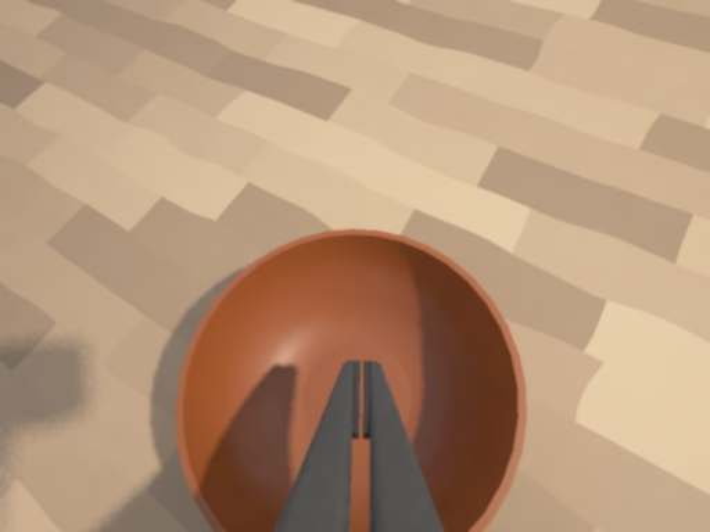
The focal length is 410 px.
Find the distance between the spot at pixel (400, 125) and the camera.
276 mm

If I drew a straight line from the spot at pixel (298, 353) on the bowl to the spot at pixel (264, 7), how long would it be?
301 mm

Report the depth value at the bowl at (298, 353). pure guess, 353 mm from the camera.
212 mm

